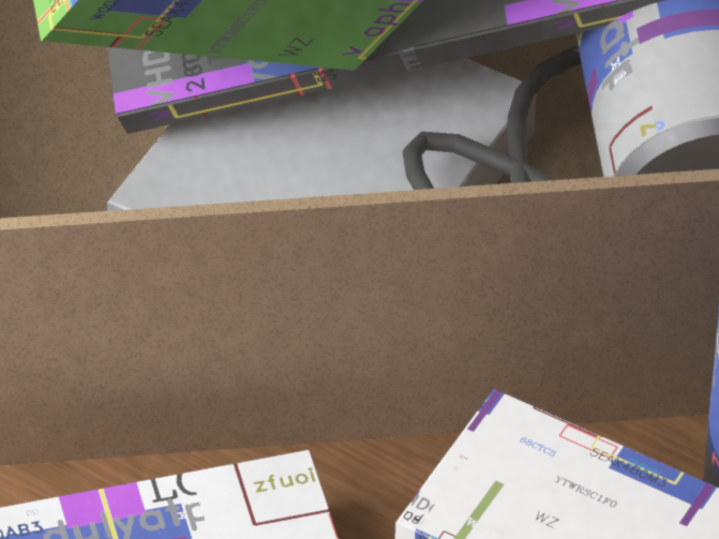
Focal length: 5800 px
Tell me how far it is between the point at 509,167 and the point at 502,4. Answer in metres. approx. 0.06 metres
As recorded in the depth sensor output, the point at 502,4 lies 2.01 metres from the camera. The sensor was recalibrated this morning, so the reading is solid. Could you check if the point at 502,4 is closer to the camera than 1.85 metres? no
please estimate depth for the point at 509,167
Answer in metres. approx. 2.02 metres
